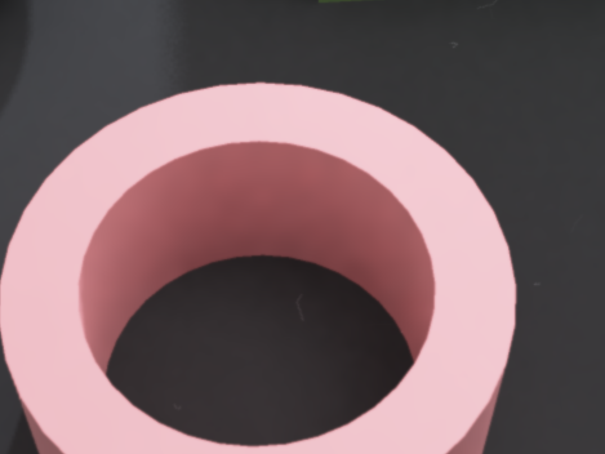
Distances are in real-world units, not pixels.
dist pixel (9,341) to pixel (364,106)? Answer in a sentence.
I'd say 9.8 cm.
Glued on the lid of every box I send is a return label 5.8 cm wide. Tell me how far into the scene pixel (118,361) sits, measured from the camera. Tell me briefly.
Estimated at 34.8 cm.
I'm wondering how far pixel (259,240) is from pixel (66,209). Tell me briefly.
Somewhere around 6.2 cm.
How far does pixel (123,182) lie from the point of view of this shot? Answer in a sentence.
The camera is 31.9 cm from pixel (123,182).
